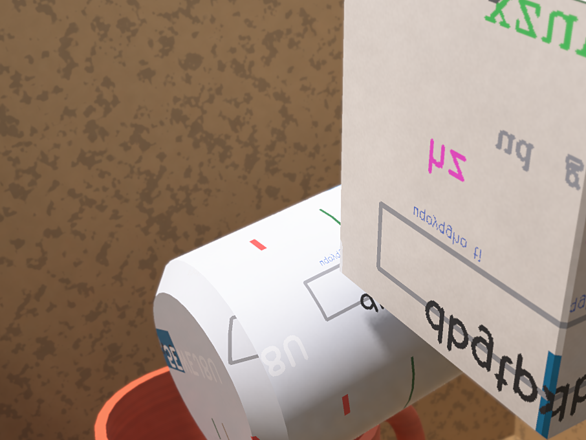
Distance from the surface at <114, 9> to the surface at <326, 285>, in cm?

13.2 cm

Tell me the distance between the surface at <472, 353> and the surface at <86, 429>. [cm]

19.2 cm

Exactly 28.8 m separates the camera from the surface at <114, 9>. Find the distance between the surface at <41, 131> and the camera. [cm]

28.6 cm

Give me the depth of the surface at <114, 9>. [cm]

That 28.8 m doesn't fit this picture. I'd estimate 28.8 cm.

